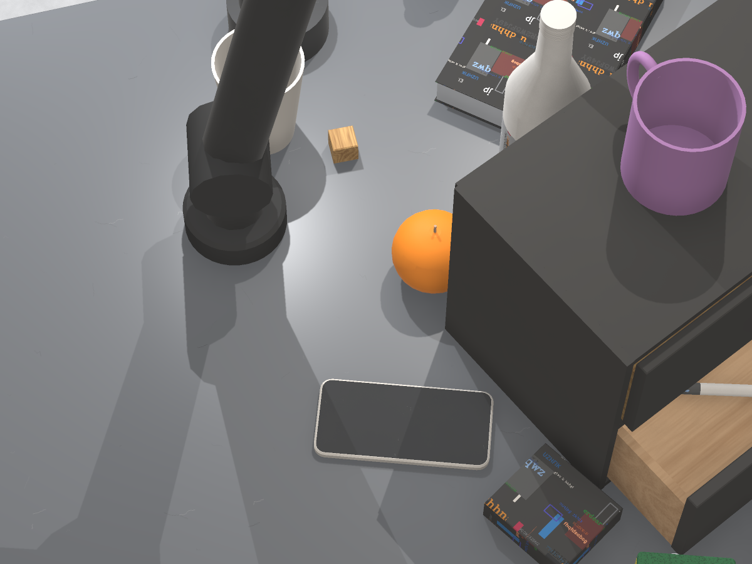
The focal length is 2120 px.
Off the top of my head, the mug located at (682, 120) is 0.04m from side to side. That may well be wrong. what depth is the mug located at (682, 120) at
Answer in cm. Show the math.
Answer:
Actual size ≈ 8.8 cm
Edge pixels: (626, 129), (737, 144)
Size in pixels = √((737 − 626)² + (144 − 129)²) = 112 px
Depth = focal length × actual size / size in pixels = 2120 × 8.8 / 112 = 166.6 cm
